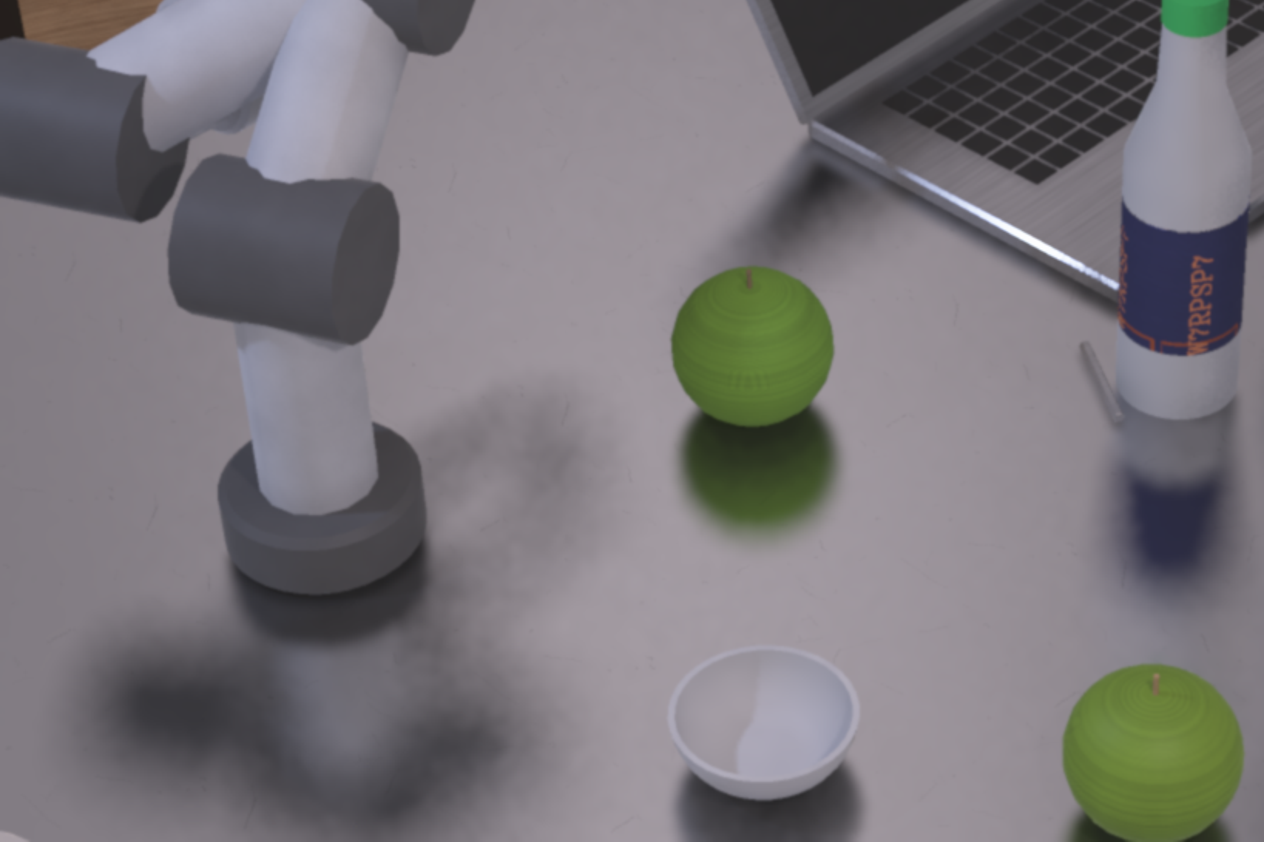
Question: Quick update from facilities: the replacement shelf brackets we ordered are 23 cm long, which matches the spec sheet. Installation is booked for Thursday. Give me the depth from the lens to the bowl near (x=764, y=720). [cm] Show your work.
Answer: Physical span ~ 8.2 cm
Edge pixels: (669, 721), (857, 721)
Span in pixels = 857 - 669 = 188 px
Focal length ~ 3570 px
Depth = focal length * physical span / span in pixels = 3570 * 8.2 / 188 = 155.7 cm
